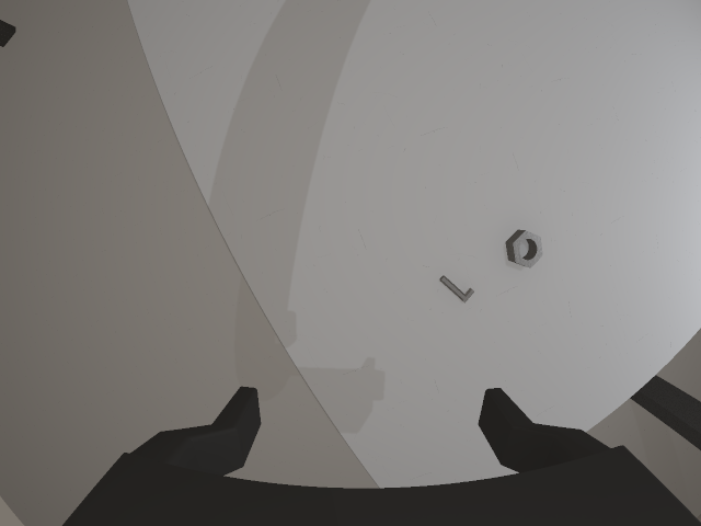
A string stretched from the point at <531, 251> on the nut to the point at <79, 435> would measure 81 inches.
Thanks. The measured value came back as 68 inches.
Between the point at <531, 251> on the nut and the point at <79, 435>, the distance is 68 inches.
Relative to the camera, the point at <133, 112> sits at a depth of 32.2 inches.
